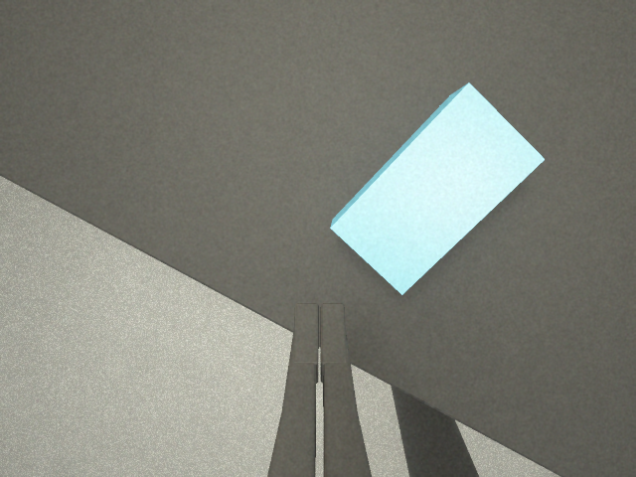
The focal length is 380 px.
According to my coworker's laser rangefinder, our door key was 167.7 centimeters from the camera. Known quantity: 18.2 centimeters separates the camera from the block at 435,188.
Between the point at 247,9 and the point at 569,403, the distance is 29.5 centimeters.
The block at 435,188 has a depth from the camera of 18.2 centimeters.
